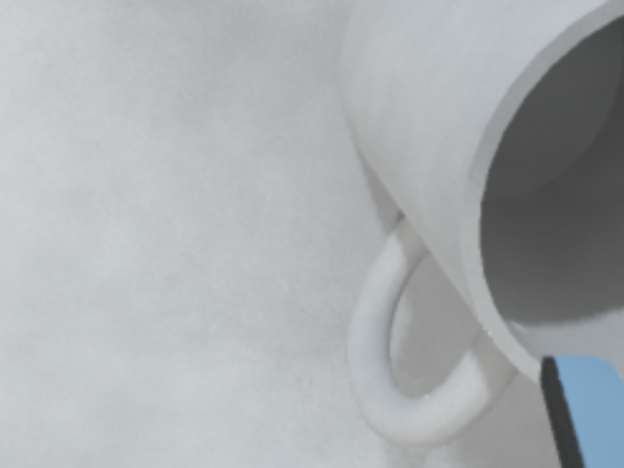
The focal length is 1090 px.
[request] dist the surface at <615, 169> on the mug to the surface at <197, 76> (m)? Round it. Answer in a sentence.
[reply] The 3D distance between the surface at <615, 169> on the mug and the surface at <197, 76> comes to 0.1 m.
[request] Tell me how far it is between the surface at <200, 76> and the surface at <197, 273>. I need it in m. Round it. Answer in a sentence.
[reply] As the crow flies, the surface at <200, 76> to the surface at <197, 273> is 0.05 m.
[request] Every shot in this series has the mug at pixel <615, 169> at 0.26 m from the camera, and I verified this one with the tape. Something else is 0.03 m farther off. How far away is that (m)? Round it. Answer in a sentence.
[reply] That comes to 0.29 m.
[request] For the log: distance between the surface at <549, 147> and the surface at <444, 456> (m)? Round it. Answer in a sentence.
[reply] The direct distance between the surface at <549, 147> and the surface at <444, 456> works out to 0.09 m.
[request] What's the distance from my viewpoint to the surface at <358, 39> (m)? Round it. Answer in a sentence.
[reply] Along the camera's viewing axis, the surface at <358, 39> is 0.25 m out.
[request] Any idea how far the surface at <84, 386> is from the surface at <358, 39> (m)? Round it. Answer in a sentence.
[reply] The Euclidean distance from the surface at <84, 386> to the surface at <358, 39> measures 0.11 m.
